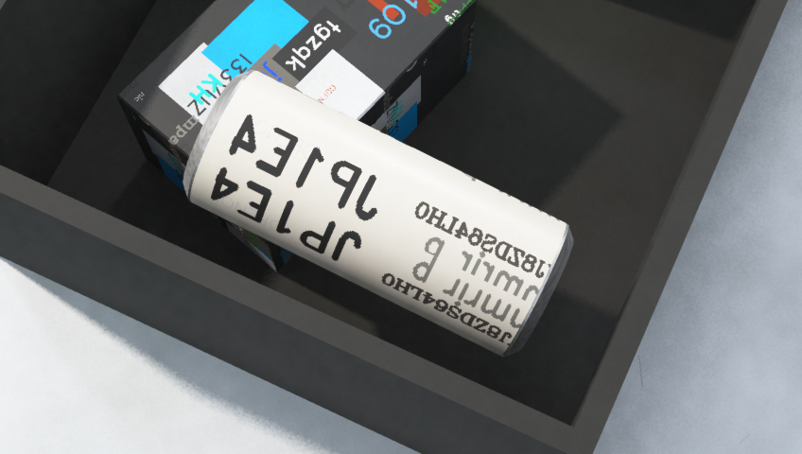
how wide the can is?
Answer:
The physical width of the can comes out to 0.052 m.
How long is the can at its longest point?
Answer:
The longest visible dimension of the can is 0.133 m.
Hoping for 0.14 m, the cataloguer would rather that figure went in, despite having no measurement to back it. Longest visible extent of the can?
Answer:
The true length of the can, not its pixel size, is 0.133 m.
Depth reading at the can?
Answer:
The depth of the can is 0.486 m.
